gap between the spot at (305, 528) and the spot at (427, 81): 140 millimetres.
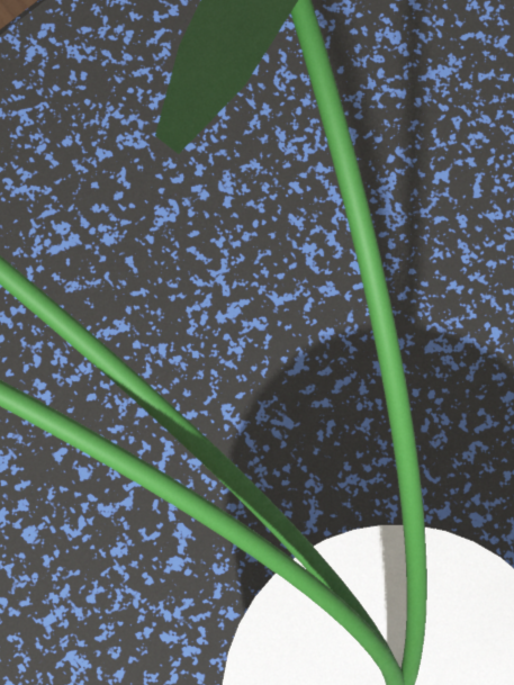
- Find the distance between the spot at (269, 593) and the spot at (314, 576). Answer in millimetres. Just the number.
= 129
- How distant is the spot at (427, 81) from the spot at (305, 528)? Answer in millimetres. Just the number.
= 140
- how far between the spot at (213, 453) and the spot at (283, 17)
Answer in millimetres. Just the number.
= 102
